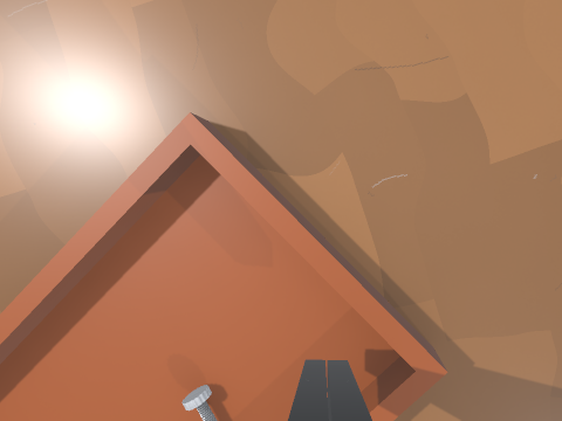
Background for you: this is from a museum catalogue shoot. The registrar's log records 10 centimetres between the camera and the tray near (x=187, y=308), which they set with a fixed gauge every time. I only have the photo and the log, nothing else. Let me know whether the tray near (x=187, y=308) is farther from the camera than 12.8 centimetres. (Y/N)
N
